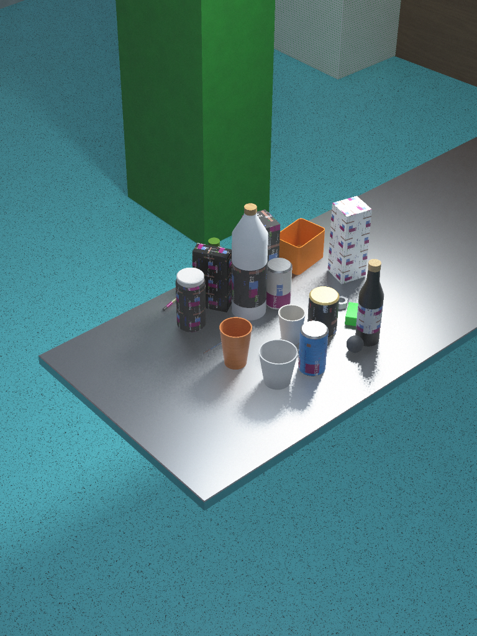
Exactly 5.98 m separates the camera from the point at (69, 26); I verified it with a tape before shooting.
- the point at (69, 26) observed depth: 5.98 m
